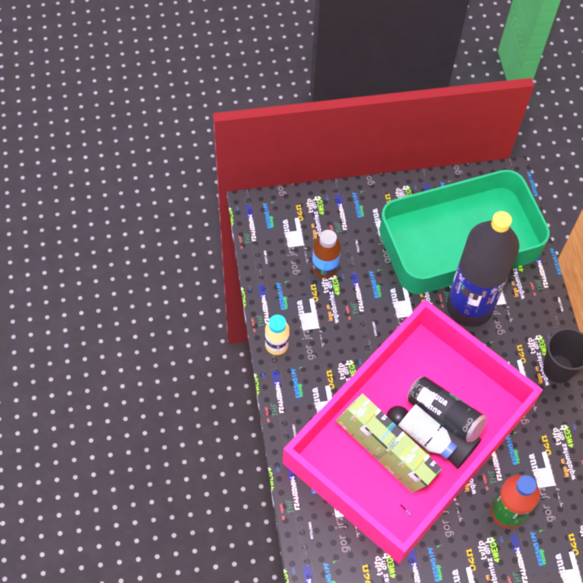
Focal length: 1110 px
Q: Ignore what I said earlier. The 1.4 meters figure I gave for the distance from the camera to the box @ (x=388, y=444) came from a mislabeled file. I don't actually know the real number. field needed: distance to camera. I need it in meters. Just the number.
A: 1.79
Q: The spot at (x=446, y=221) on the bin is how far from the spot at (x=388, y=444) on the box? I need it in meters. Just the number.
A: 0.54
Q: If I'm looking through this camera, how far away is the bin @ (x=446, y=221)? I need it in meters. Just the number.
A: 2.14
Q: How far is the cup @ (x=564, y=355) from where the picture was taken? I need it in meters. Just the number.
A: 2.01
